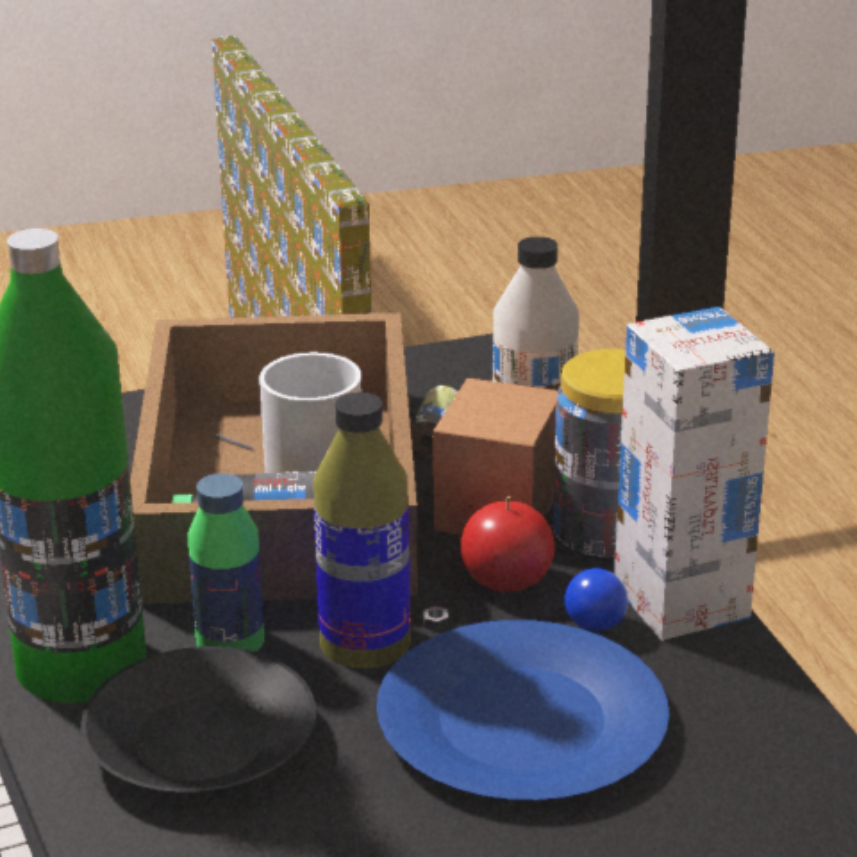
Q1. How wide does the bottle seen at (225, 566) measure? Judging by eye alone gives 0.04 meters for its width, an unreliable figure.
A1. 0.05 meters

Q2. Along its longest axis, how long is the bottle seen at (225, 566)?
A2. 0.12 meters

